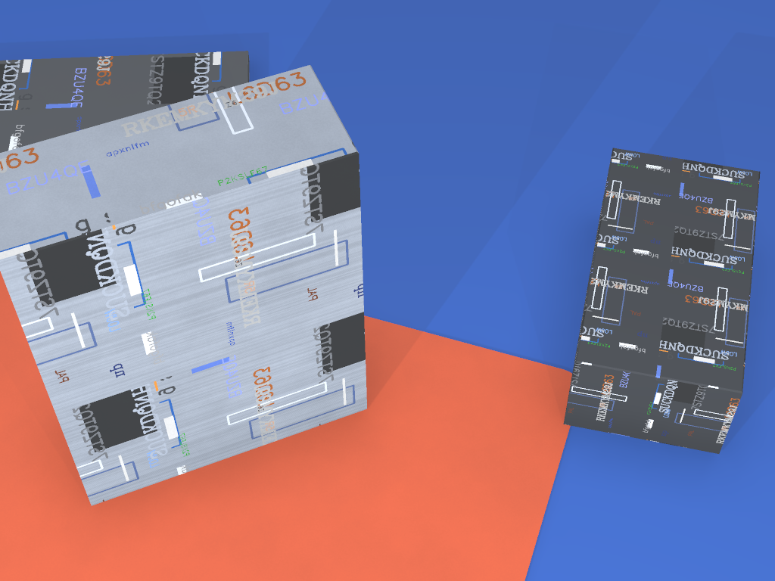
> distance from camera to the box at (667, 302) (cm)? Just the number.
73.7
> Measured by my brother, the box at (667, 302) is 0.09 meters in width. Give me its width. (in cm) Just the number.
9
